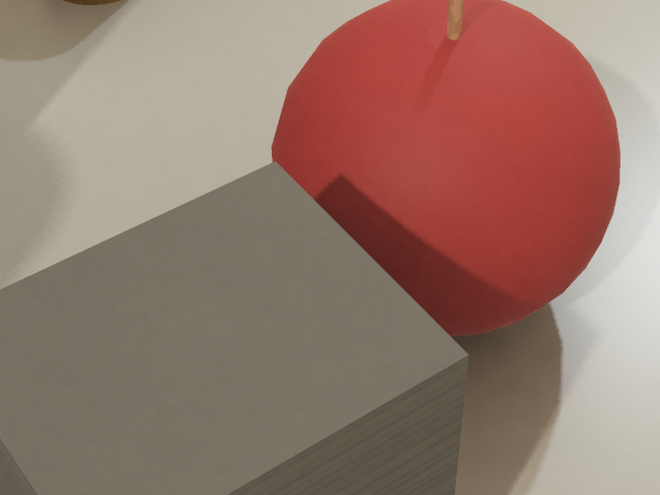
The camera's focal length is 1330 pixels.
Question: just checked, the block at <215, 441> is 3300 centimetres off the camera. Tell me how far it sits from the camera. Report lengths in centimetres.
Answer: It looks closer to 16 centimetres, so I'd double-check that 3300 centimetres.

